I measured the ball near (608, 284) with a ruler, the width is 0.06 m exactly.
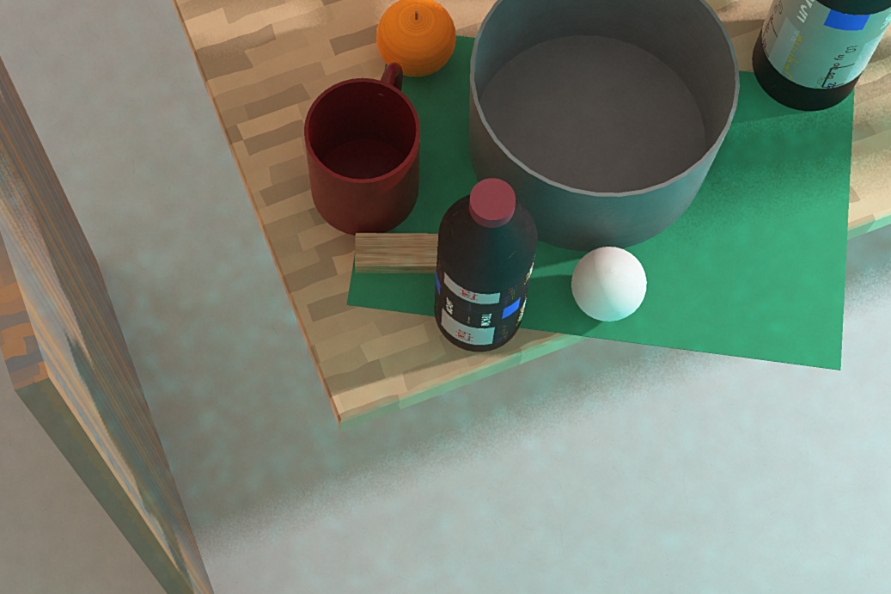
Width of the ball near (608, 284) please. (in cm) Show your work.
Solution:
Actual size ≈ 6.0 cm (as stated)
Answer: 6.0 cm
